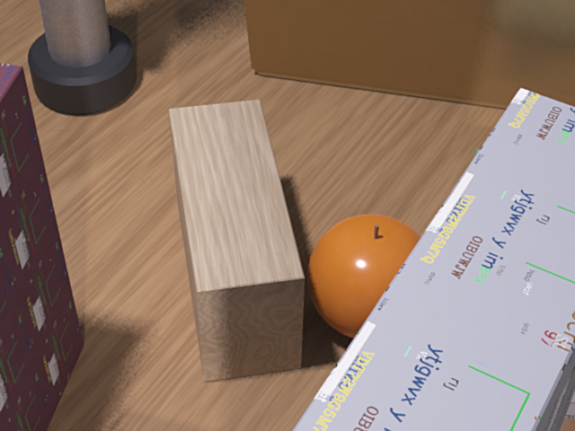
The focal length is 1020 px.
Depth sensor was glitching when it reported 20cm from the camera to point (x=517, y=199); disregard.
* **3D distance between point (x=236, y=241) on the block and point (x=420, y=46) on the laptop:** 25cm
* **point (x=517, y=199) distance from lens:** 30.9cm
